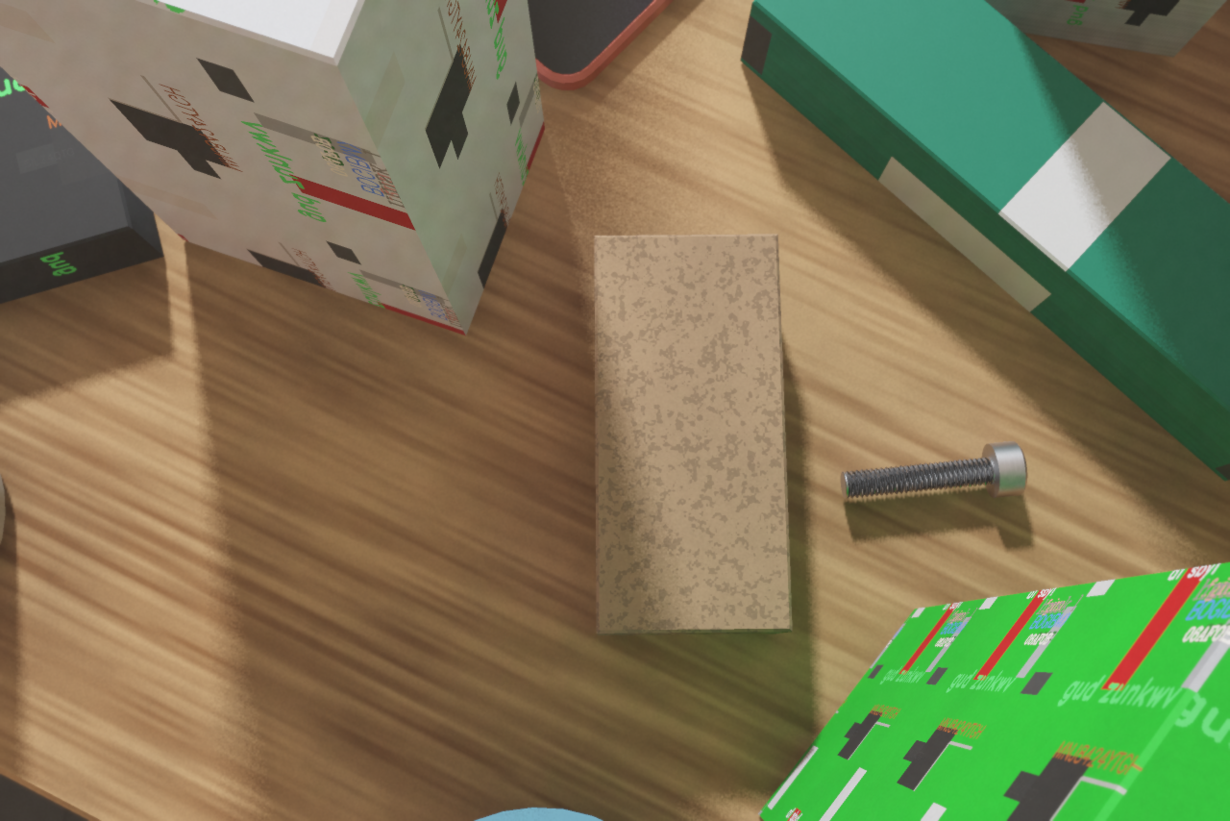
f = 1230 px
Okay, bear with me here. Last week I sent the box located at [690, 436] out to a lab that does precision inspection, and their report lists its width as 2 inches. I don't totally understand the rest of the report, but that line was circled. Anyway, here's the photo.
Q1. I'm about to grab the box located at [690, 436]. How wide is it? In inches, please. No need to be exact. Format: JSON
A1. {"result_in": 2}

